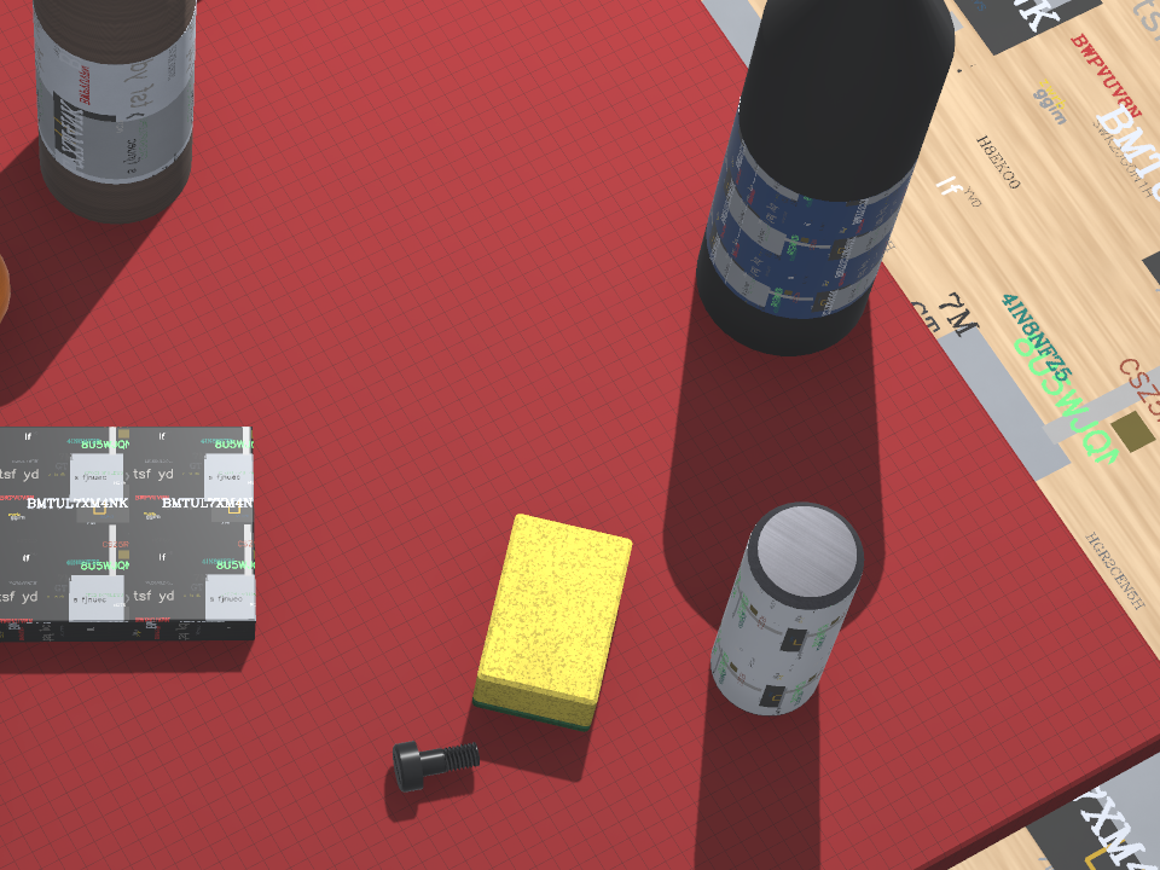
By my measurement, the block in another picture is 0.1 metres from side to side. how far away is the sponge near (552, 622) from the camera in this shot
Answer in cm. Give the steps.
Real size ≈ 5.6 cm
Endpoints: (493, 609), (610, 636)
Size in pixels = √((610 - 493)² + (636 - 609)²) = 120 px
Focal length ≈ 3890 px
Depth = focal length × real size / size in pixels = 3890 × 5.6 / 120 = 181.5 cm
